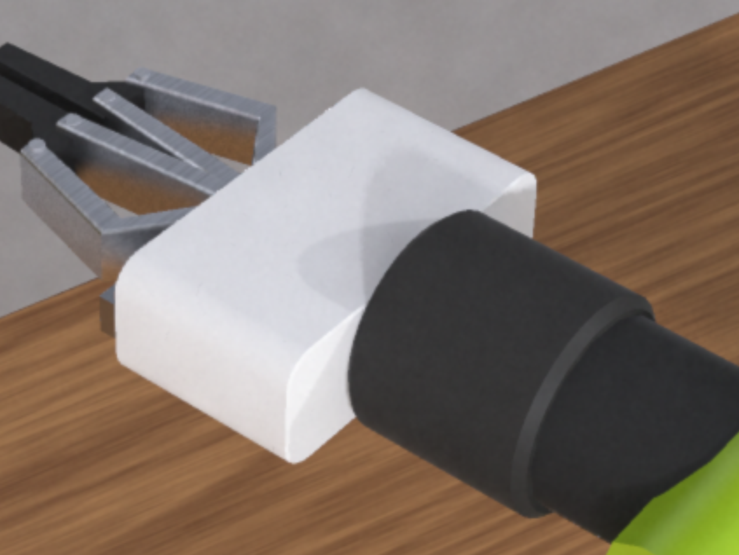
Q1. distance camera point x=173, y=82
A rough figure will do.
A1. Around 88 cm.

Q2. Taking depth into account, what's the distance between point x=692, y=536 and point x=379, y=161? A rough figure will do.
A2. Around 16 cm.

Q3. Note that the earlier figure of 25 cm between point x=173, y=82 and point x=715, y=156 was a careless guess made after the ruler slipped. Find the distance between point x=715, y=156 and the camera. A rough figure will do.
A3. Around 106 cm.

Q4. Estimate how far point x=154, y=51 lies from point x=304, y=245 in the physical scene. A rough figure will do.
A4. Around 141 cm.

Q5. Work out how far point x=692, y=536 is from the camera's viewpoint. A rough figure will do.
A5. Around 73 cm.

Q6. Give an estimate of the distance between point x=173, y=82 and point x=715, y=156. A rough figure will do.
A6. Around 26 cm.

